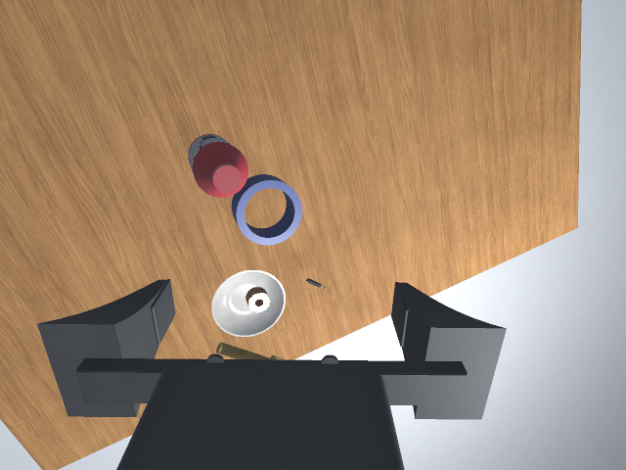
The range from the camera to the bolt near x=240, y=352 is 0.669m.
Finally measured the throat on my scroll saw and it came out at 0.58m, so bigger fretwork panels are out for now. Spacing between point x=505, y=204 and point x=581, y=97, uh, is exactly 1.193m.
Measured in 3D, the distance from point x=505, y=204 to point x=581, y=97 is 1.193m.
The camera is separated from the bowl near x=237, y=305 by 0.66m.
